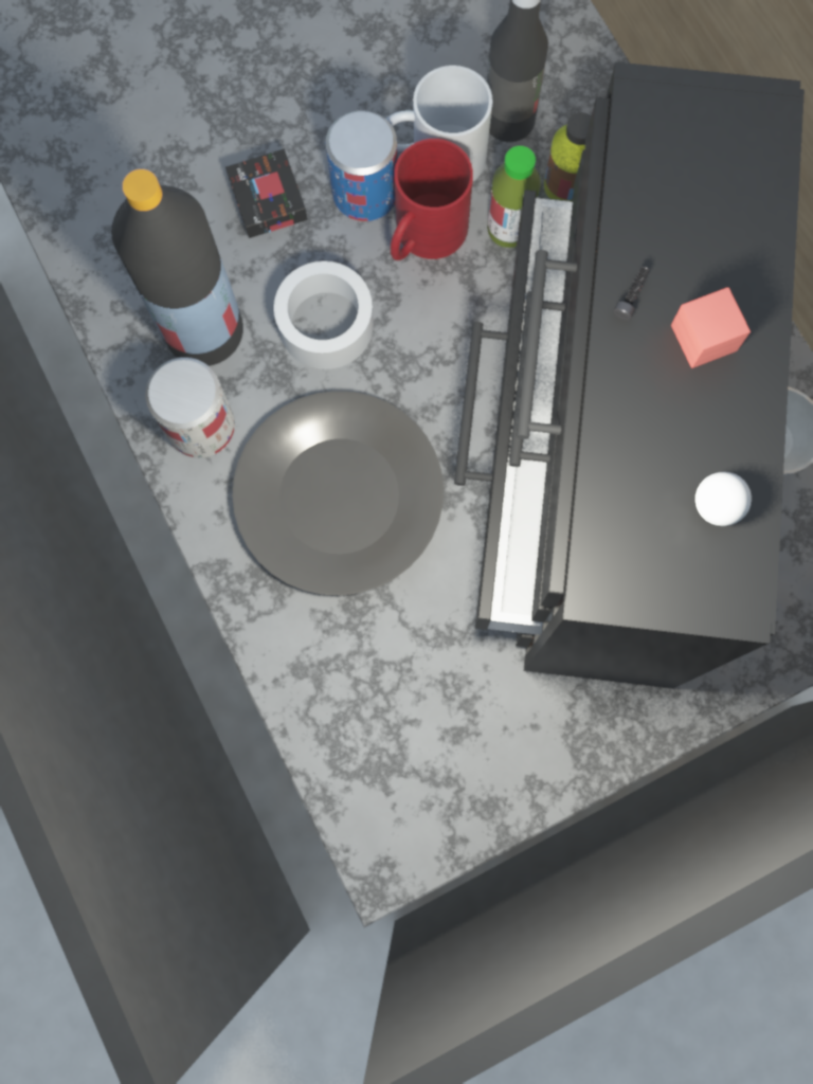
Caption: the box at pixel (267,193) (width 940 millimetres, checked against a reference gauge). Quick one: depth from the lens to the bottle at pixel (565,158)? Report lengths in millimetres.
Approximately 1262 millimetres.
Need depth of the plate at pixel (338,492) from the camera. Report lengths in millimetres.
Approximately 1273 millimetres.
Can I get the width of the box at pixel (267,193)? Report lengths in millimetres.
940 millimetres can't be right. It looks like about 69 millimetres.
